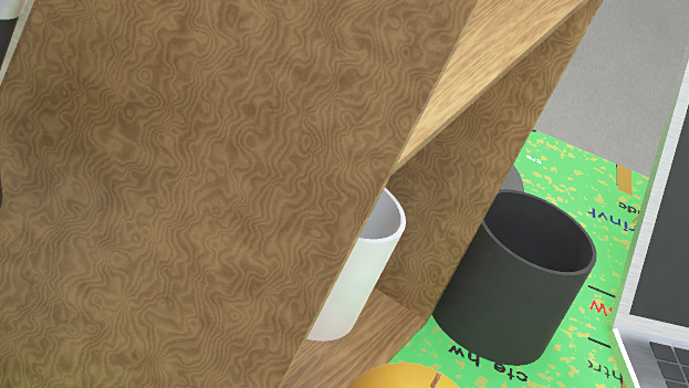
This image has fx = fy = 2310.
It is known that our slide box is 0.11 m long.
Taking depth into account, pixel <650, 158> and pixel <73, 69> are 2.71 m apart.
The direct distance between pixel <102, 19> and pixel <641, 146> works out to 2.74 m.
